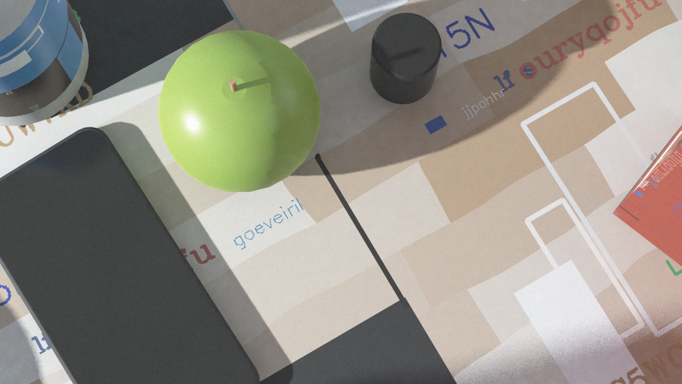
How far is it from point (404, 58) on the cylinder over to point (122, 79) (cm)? 13.7 cm
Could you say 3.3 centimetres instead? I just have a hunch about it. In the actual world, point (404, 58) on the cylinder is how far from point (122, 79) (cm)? 13.7 cm
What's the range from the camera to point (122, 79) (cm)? 60.4 cm
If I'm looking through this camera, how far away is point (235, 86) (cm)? 52.9 cm
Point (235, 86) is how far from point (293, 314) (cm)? 11.3 cm
